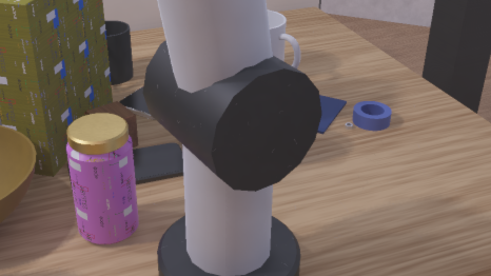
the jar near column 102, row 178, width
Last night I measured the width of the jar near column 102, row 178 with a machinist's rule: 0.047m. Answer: 0.047m wide.
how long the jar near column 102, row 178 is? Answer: It's 0.104m long.
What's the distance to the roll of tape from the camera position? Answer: Depth: 0.653m.
